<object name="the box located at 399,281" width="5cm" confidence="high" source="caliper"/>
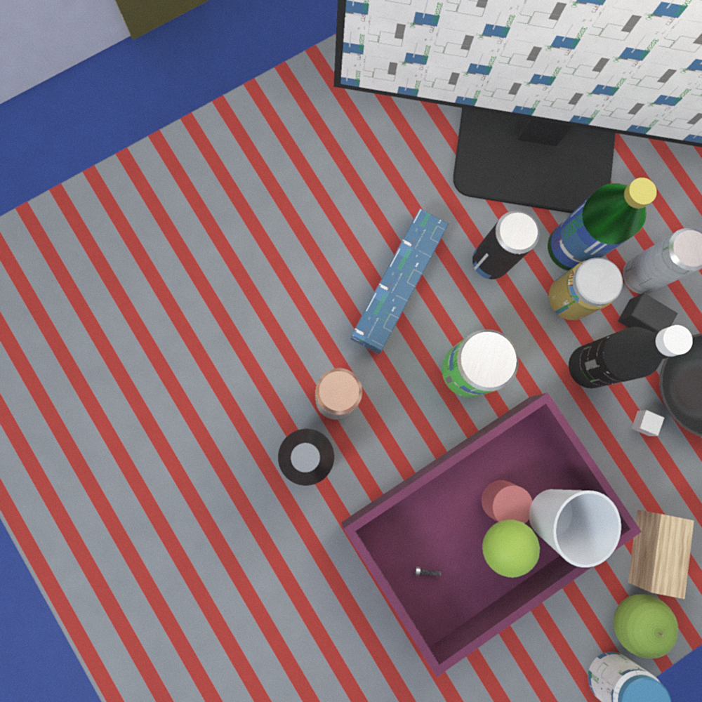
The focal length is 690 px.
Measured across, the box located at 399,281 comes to 5cm.
